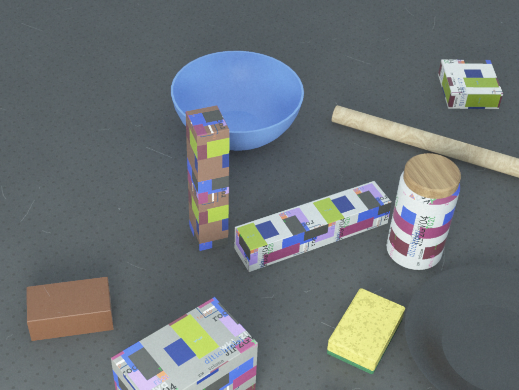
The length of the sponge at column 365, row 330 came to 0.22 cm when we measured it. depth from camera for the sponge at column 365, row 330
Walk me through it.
0.22 cm can't be right, so I'll go by the picture.
Actual span ≈ 8.9 cm
Edges: (347, 362), (383, 297)
Span in the image = √((383 - 347)² + (362 - 297)²) = 74 px
Focal length ≈ 850 px
Distance = focal length × actual span / span in the image = 850 × 8.9 / 74 = 102.2 cm
